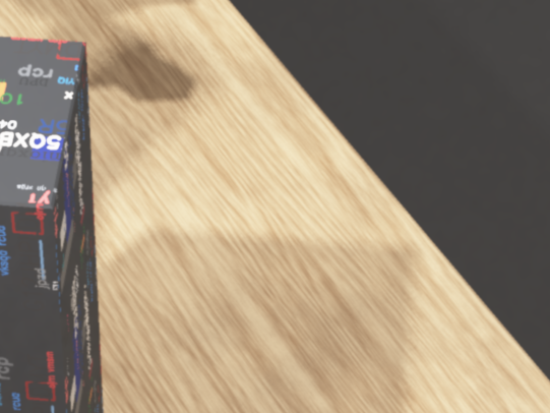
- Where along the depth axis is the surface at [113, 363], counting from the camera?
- About 878mm.
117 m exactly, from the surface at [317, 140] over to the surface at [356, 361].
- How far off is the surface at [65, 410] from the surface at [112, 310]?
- About 172mm.
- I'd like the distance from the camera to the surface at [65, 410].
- About 726mm.
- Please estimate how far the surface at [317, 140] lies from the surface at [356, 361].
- Roughly 117mm. The 117 m figure must have the wrong number or unit.
